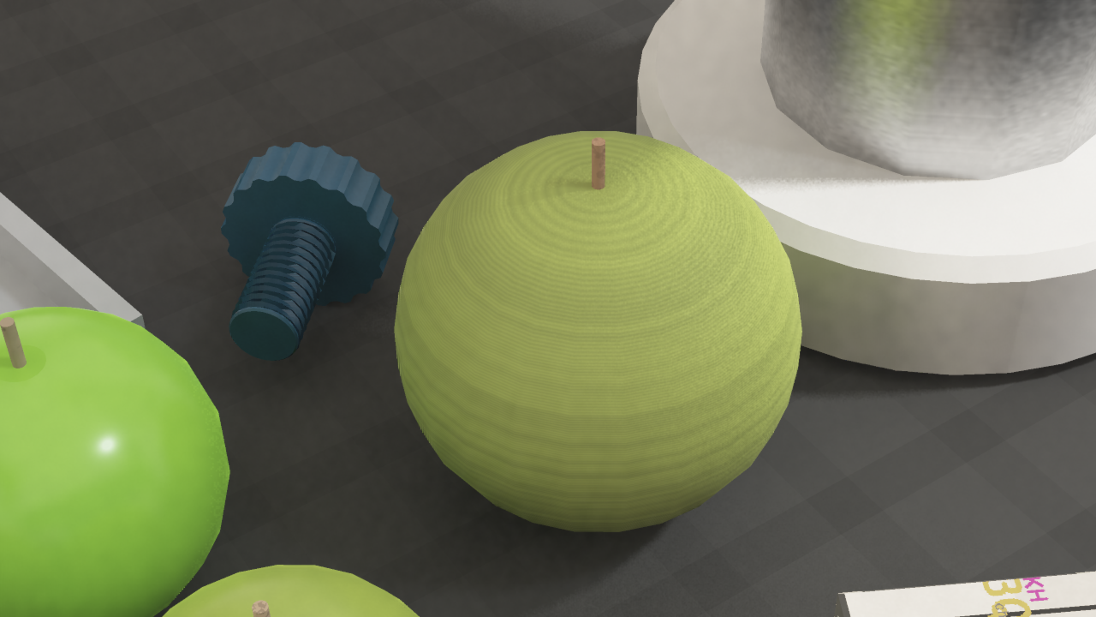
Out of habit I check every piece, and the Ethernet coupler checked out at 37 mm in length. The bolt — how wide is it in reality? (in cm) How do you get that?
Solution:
Distance from the camera ≈ 40.9 cm
Edges: (222, 224), (371, 284)
Size in pixels = √((371 − 222)² + (284 − 224)²) = 161 px
Focal length ≈ 1800 px
Real size = distance from the camera × size in pixels ÷ focal length = 40.9 × 161 ÷ 1800 = 3.7 cm
